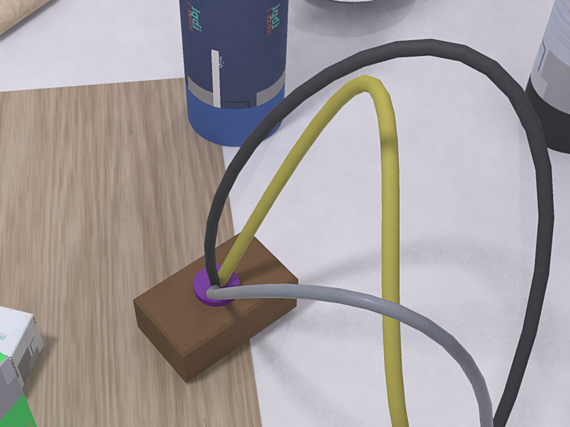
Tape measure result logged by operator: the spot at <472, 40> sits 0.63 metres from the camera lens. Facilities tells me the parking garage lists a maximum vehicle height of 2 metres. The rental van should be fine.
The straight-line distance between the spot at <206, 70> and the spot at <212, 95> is 0.019 metres.
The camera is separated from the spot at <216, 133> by 0.552 metres.
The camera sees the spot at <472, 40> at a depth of 0.63 metres.
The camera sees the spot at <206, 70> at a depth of 0.514 metres.
